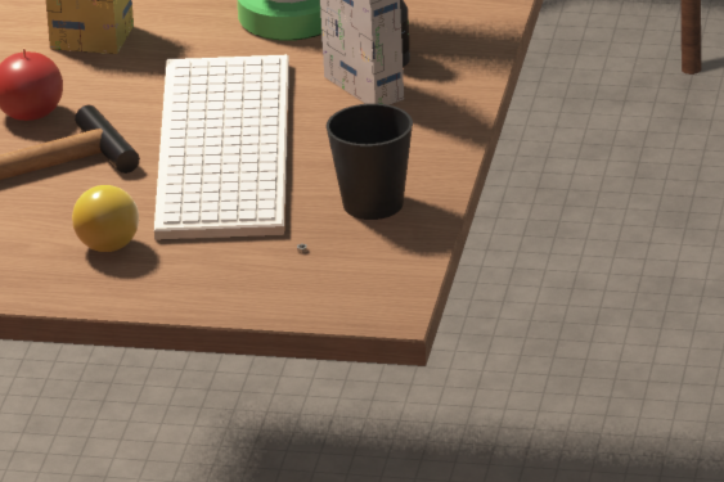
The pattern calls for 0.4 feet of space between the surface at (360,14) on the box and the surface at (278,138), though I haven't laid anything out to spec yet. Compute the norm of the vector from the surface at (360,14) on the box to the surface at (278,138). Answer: 0.5 feet.
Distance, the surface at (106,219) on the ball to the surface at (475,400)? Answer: 4.2 feet.
